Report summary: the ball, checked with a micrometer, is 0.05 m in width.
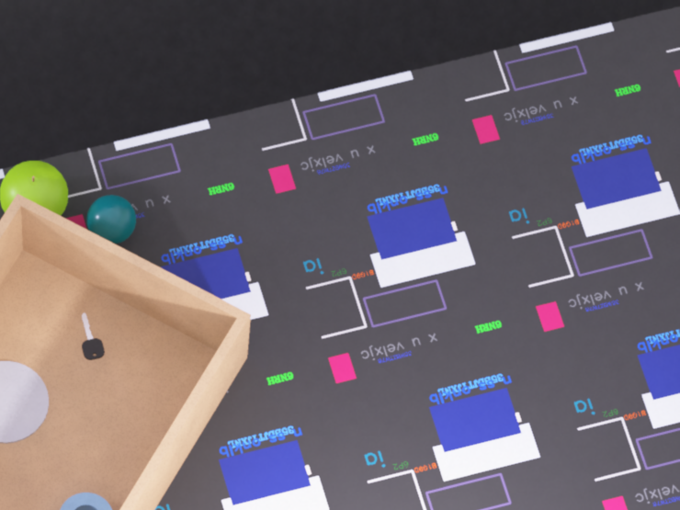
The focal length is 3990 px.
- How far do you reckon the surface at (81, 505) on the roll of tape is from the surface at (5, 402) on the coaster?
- approx. 0.14 m
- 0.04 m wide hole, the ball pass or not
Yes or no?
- no
